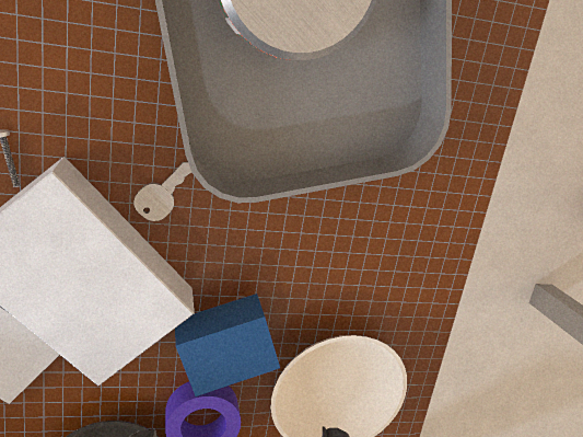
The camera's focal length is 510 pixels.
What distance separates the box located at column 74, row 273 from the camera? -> About 27.9 cm.
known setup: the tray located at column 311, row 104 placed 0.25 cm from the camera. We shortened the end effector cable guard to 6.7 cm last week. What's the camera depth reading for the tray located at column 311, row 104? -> About 30.6 cm, going by the photo. Is 0.25 cm a typo?
